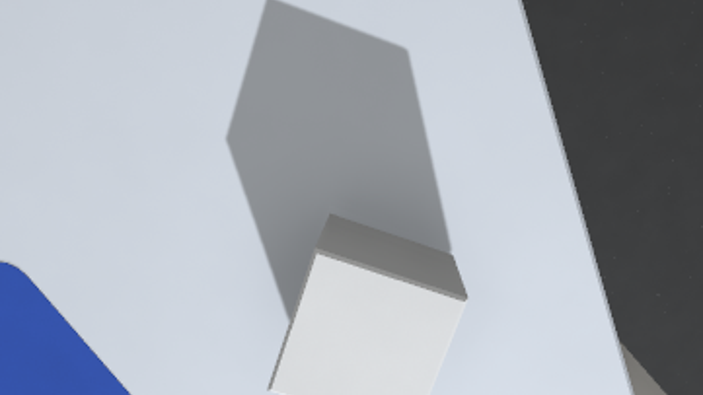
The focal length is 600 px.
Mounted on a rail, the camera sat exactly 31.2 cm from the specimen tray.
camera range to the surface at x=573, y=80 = 106.2 cm
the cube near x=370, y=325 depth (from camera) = 20.3 cm
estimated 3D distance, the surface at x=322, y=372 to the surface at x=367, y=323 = 2.4 cm
